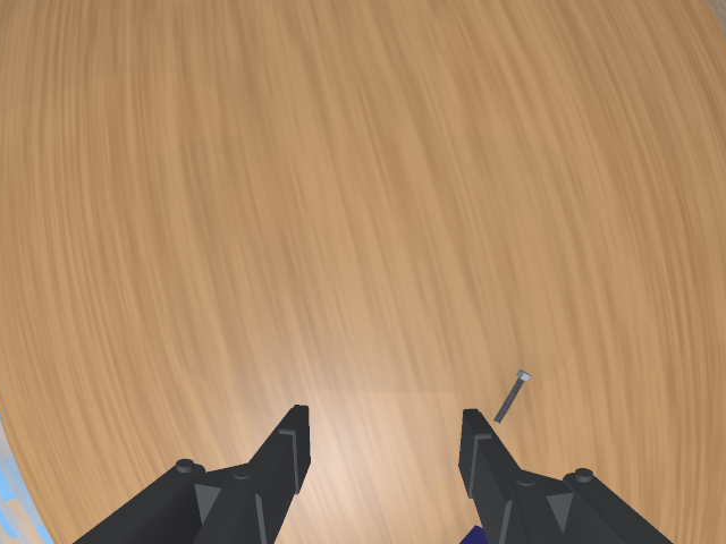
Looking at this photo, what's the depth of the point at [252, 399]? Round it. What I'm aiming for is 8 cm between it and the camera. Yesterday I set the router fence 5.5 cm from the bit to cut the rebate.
Its depth is about 14 cm.
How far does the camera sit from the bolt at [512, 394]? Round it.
13 cm from the camera.
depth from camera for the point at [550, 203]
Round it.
Approximately 13 cm.
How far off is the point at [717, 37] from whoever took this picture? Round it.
That's 13 cm.
